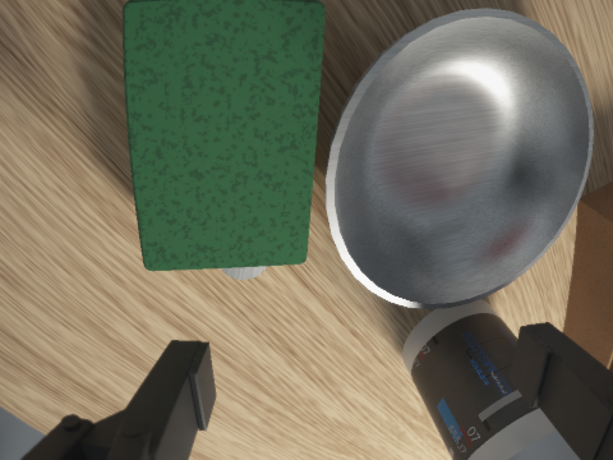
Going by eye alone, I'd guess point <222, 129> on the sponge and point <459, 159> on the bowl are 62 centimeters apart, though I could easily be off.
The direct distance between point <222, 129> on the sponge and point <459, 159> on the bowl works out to 11 centimeters.
